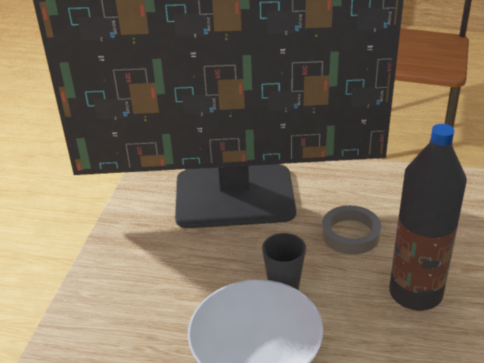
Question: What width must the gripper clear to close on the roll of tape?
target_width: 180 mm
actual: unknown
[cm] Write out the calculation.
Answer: Distance ≈ 120.0 cm
Opposite edges: (321, 229), (380, 229)
Size in pixels = 380 - 321 = 59 px
Focal length ≈ 690 px
Physical size = distance × size in pixels / focal length = 120.0 × 59 / 690 = 10.3 cm
